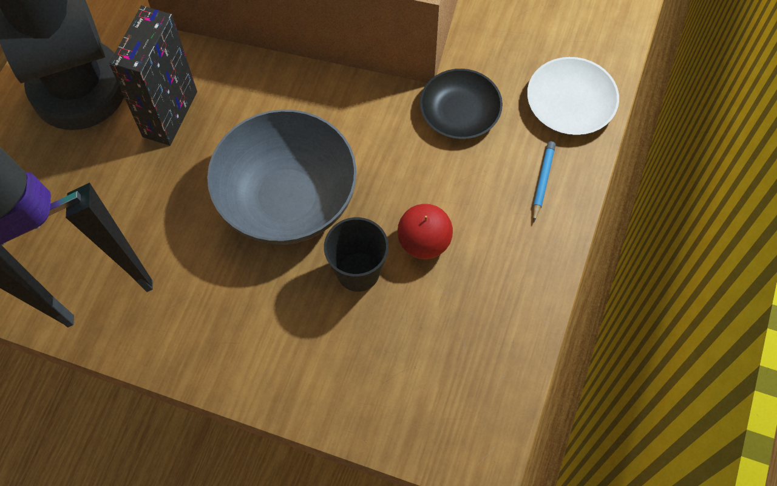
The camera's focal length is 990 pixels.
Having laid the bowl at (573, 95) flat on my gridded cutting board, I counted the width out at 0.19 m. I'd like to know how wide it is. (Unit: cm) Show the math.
True size ≈ 19.0 cm (given)
Answer: 19.0 cm
